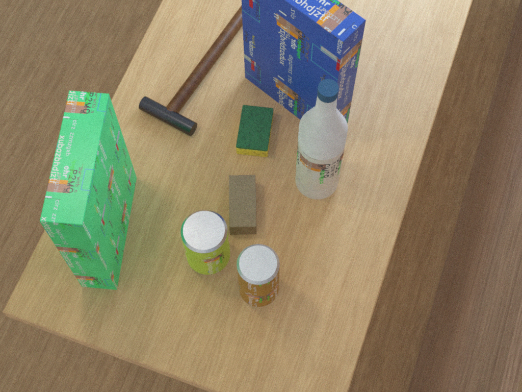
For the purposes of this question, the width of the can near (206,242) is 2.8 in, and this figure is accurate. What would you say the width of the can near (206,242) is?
2.8 in.

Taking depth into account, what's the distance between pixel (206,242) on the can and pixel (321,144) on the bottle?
9.3 in.

